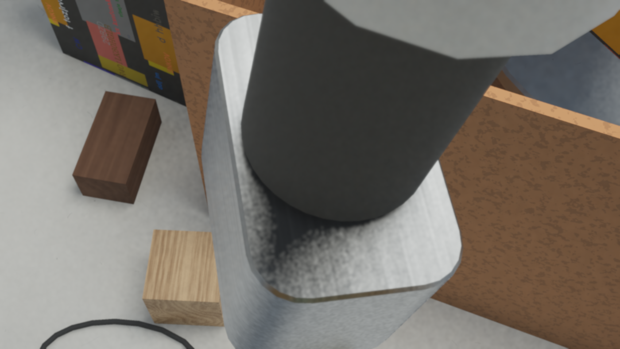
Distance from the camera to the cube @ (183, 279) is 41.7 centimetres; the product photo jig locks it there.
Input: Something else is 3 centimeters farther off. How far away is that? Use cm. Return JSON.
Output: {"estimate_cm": 44.7}
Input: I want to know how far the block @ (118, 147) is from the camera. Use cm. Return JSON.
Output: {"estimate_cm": 47.8}
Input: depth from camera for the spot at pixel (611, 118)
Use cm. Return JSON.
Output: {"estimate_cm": 43.9}
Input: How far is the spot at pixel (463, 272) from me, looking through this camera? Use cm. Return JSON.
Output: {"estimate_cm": 41.4}
